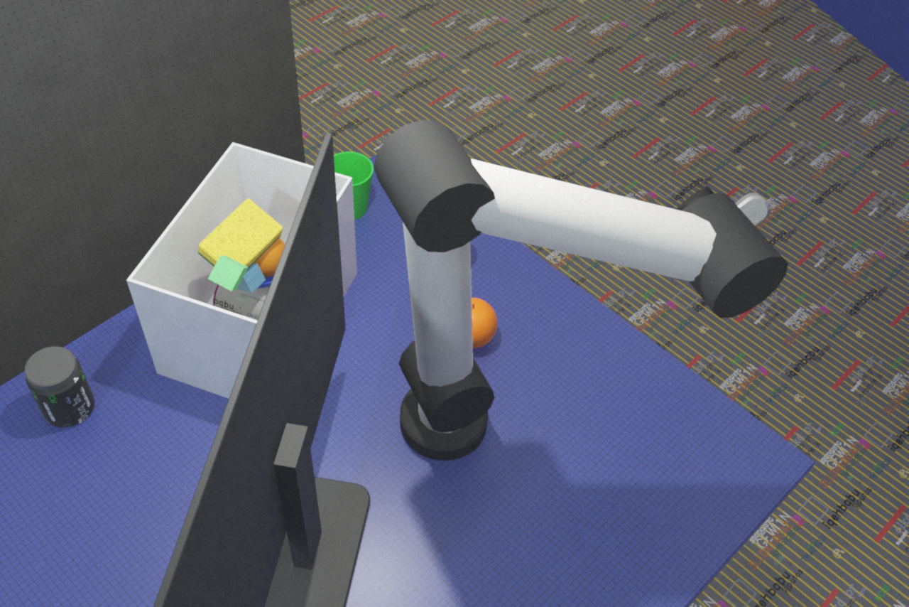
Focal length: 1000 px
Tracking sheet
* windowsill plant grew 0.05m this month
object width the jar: 0.07m.
